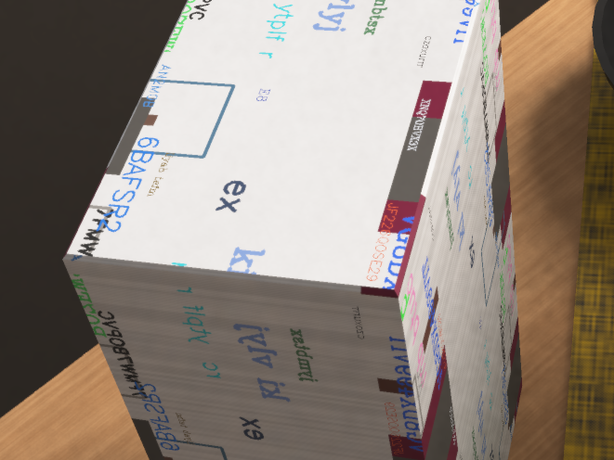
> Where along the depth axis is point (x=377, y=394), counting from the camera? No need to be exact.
Roughly 0.26m.
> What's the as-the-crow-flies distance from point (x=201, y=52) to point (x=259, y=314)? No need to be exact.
Roughly 0.06m.
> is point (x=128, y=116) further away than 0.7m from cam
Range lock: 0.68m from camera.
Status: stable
No.
